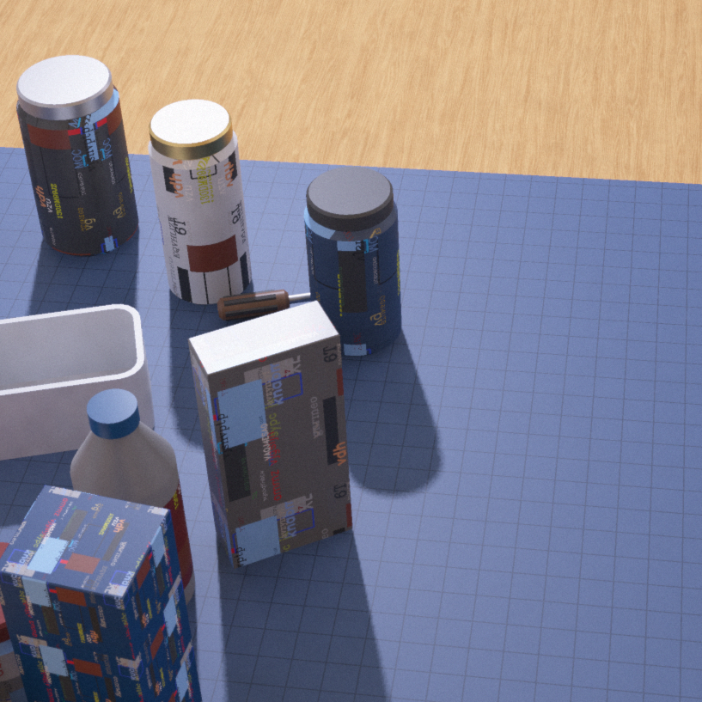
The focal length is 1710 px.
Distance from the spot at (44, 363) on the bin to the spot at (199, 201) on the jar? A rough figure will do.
approximately 17 centimetres
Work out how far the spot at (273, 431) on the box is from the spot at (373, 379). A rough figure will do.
approximately 21 centimetres
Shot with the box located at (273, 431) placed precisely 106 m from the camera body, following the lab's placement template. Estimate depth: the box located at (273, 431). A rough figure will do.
106 m can't be right. It looks like about 106 centimetres.
